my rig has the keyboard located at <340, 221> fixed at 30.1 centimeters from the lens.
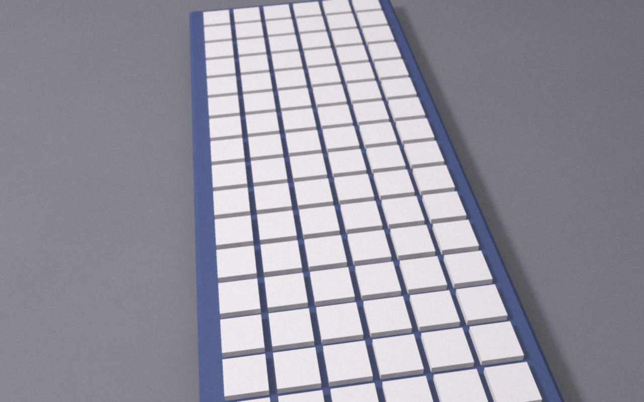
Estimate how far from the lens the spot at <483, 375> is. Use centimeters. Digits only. 24.7
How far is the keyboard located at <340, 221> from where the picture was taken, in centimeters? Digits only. 30.1
